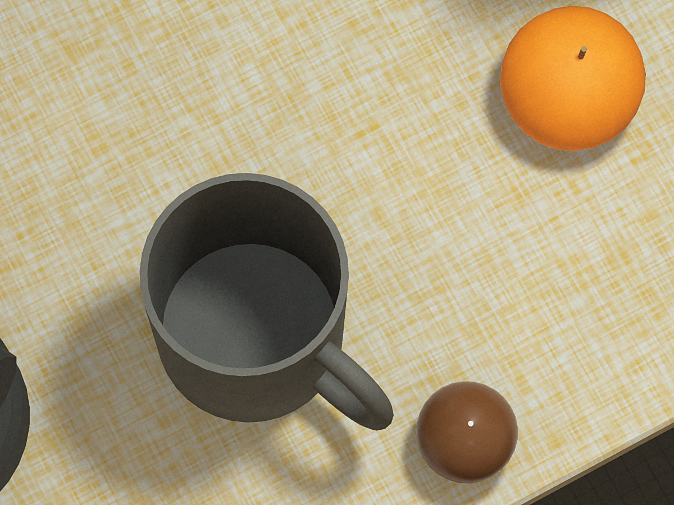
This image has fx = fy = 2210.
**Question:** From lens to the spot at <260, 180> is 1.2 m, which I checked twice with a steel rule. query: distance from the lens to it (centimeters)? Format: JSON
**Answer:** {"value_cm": 120}

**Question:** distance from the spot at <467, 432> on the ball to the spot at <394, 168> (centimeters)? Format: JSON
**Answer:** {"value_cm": 18.7}

